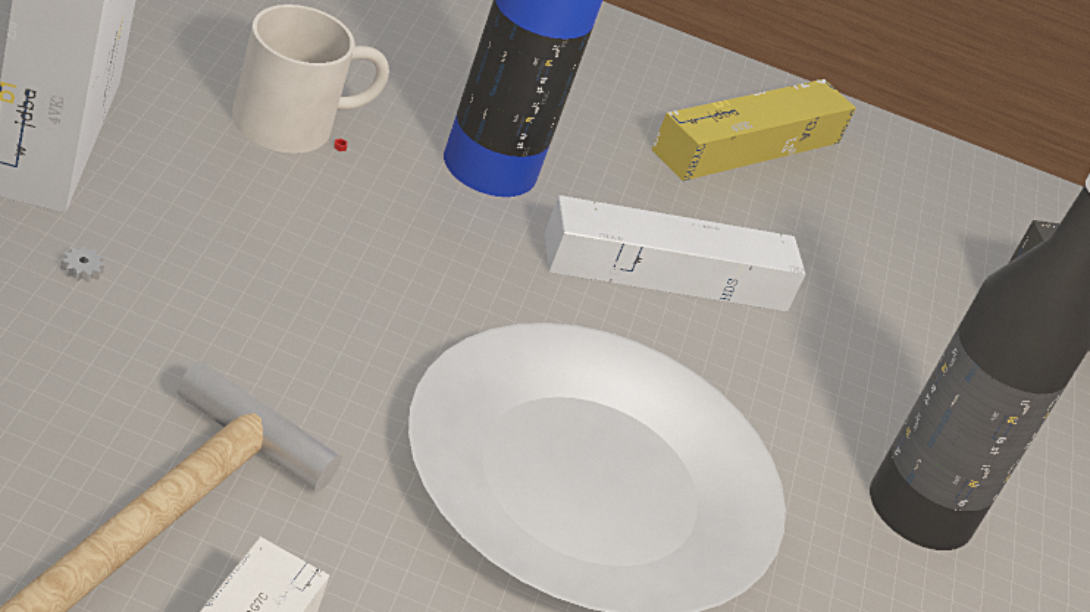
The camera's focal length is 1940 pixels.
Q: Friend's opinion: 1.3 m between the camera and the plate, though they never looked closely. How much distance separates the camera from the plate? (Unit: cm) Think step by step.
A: Actual size ≈ 25.2 cm
Edges: (416, 387), (776, 551)
Size in pixels = sqrt((776 - 416)^2 + (551 - 387)^2) = 396 px
Depth = focal length * actual size / size in pixels = 1940 * 25.2 / 396 = 123.5 cm
